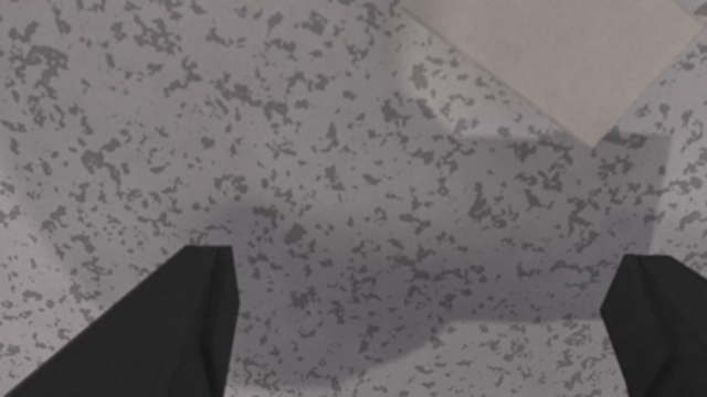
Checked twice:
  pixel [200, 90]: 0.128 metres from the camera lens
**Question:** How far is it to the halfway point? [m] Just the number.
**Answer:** 0.064

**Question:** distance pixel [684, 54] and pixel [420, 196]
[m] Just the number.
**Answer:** 0.058

